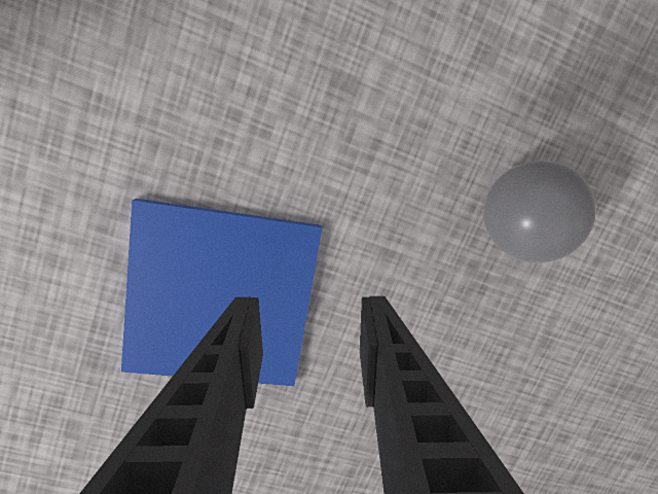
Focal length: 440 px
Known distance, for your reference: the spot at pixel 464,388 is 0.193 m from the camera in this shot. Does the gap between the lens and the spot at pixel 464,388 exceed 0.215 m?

No

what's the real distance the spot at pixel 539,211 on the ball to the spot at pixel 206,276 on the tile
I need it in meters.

About 0.114 m

